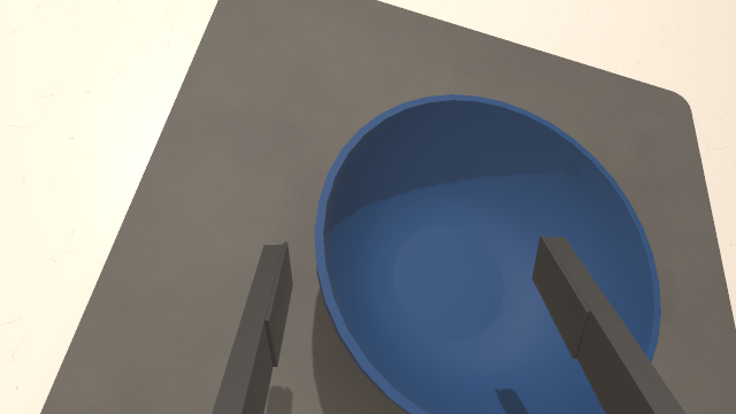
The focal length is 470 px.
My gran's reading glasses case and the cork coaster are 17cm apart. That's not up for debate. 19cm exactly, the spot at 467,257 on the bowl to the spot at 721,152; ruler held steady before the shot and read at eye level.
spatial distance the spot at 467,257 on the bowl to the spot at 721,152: 19cm
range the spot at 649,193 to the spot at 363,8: 18.3cm
